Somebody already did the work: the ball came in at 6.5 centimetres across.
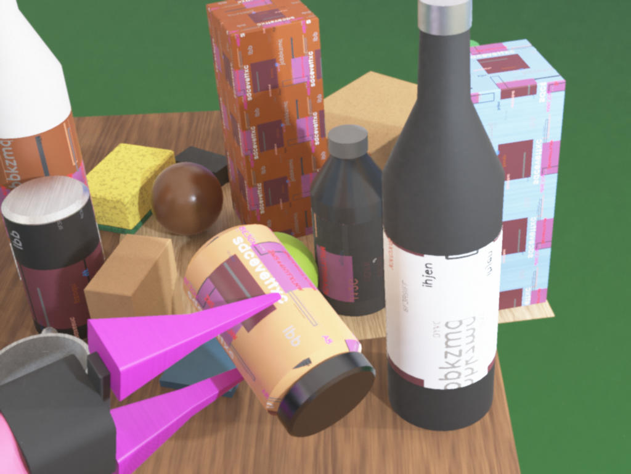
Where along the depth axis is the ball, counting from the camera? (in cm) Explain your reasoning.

Actual span ~ 6.5 cm (given)
Endpoints: (160, 224), (212, 173)
Span in the image = sqrt((212 - 160)**2 + (224 - 173)**2) = 73 px
Focal length ~ 980 px
Distance from the camera = focal length * actual span / span in the image = 980 * 6.5 / 73 = 87.3 cm
